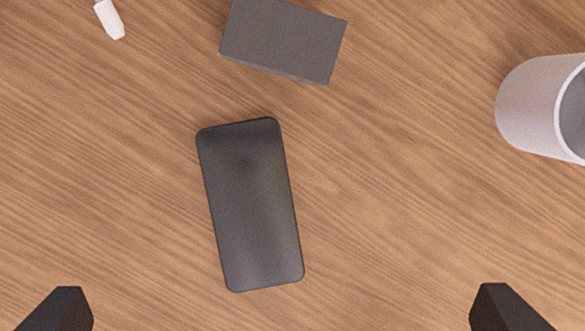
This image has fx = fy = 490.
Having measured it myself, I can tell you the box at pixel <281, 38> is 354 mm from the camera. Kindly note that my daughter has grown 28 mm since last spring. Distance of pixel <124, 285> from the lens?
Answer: ~463 mm
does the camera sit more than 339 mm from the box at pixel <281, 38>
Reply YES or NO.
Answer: YES
